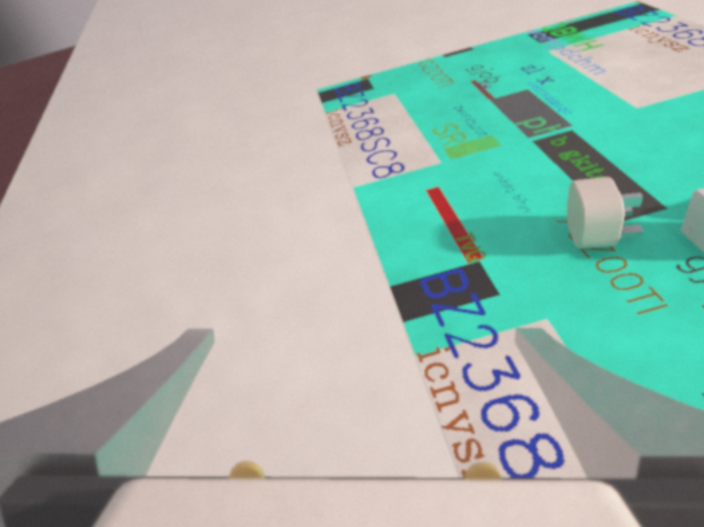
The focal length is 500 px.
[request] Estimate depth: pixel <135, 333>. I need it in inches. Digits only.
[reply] 14.4
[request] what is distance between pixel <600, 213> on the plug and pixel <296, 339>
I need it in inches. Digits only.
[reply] 8.3
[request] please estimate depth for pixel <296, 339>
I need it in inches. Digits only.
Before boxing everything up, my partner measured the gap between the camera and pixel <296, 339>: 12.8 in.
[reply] 12.8
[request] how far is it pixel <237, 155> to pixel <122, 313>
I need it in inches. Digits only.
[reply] 8.8
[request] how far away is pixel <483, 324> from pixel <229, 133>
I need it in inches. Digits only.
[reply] 15.7
